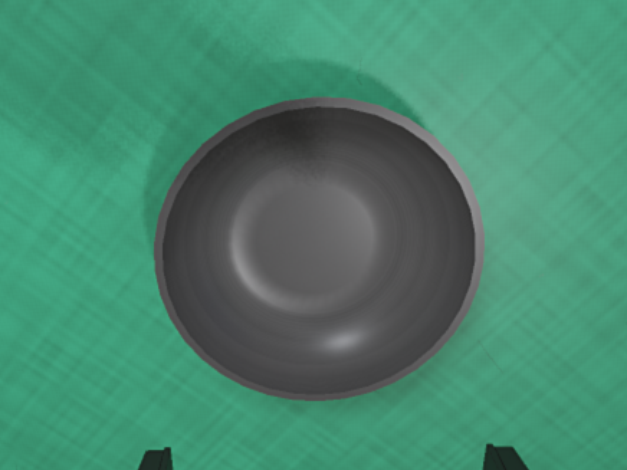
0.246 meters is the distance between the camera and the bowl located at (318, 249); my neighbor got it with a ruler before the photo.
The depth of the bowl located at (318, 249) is 0.246 meters.
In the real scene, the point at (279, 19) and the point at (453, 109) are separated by 0.068 meters, point to point.
